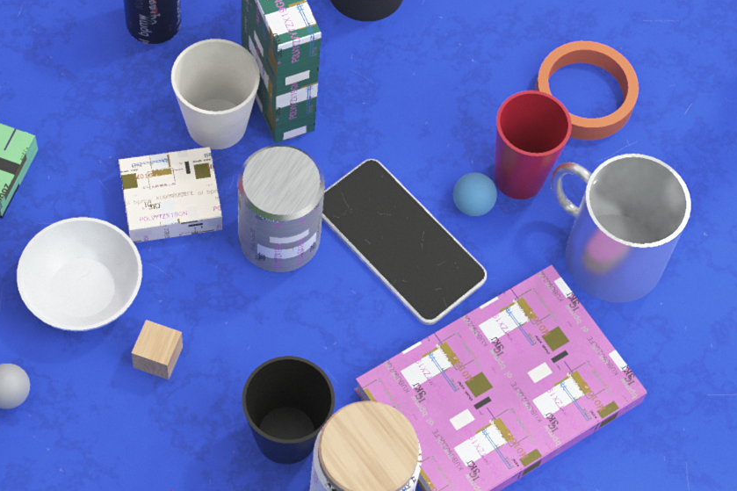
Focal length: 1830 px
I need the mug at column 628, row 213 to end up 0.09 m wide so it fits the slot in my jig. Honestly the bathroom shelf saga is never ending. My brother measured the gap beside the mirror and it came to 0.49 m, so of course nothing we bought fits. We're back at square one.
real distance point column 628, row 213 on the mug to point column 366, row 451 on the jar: 0.39 m
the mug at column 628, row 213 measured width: 0.11 m
